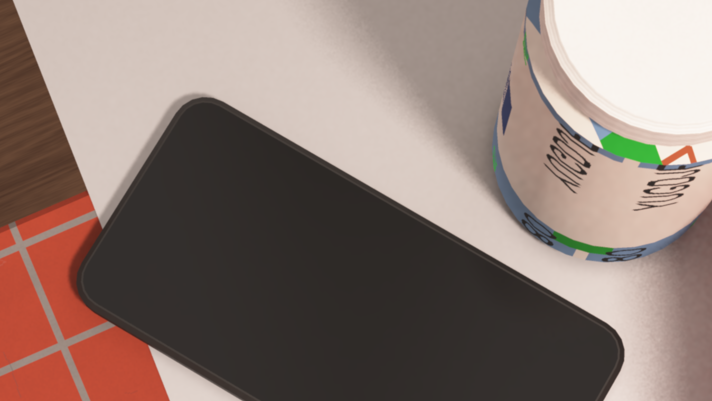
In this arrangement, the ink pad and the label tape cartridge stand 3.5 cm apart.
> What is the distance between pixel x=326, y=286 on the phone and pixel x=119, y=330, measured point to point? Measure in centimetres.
5.9 centimetres.
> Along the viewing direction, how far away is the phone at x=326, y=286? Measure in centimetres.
59.5 centimetres.
